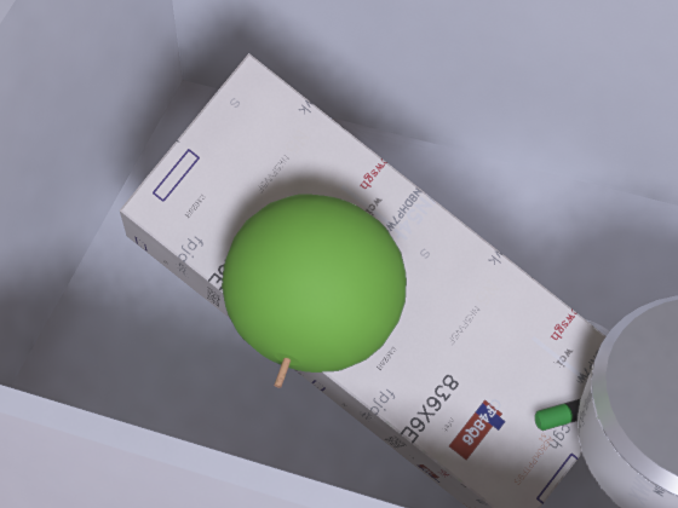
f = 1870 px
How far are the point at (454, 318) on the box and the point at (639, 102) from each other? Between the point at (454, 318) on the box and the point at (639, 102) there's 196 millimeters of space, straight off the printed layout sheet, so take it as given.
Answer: 196 millimeters
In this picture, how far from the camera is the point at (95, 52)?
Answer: 876 millimeters
